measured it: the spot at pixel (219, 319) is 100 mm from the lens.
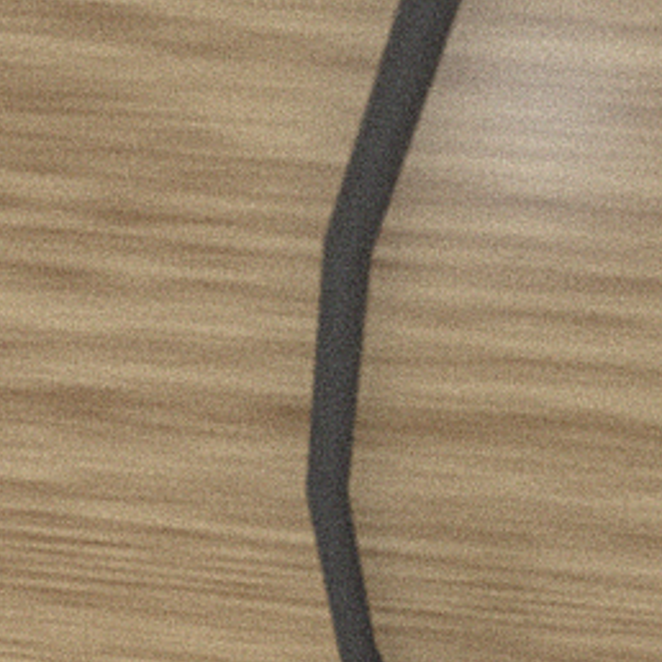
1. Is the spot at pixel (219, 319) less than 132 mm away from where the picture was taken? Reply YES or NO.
YES.
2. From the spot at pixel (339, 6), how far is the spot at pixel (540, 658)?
85 mm.
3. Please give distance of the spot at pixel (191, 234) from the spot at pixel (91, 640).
66 mm.
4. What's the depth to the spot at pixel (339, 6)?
85 mm.
